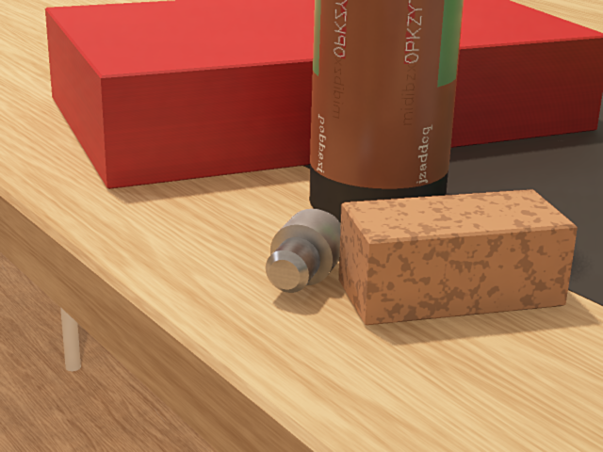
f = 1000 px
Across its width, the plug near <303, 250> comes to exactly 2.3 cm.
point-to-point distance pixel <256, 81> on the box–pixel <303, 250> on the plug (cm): 12.4
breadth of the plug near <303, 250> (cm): 2.3
